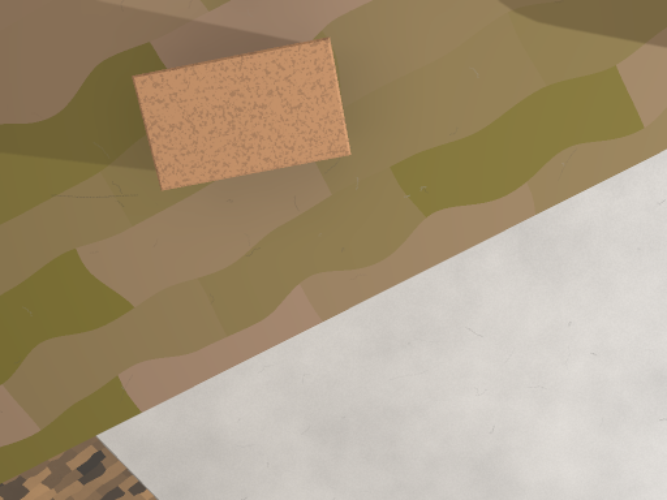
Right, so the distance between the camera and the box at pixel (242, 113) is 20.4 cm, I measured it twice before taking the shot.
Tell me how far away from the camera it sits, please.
20.4 cm
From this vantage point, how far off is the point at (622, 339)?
27.3 cm
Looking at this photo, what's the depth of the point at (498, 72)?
24.6 cm
